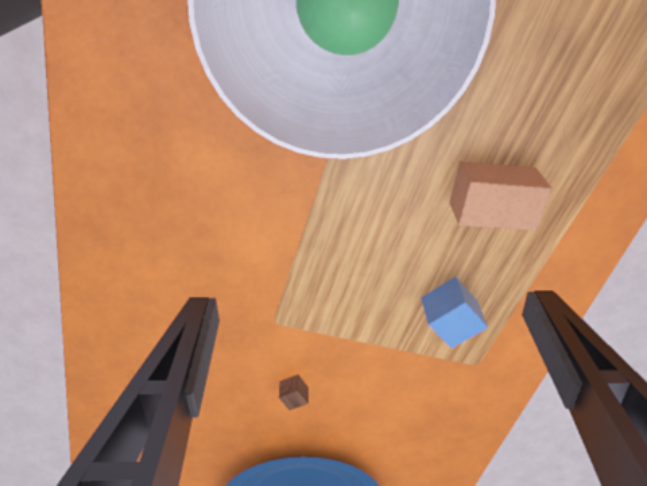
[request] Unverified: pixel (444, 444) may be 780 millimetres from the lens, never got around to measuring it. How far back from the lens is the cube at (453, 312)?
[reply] ~495 millimetres.
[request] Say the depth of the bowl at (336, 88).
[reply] ~403 millimetres.
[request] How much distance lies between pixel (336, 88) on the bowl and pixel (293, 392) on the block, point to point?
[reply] ~331 millimetres.
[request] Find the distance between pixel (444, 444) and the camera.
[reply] ~676 millimetres.
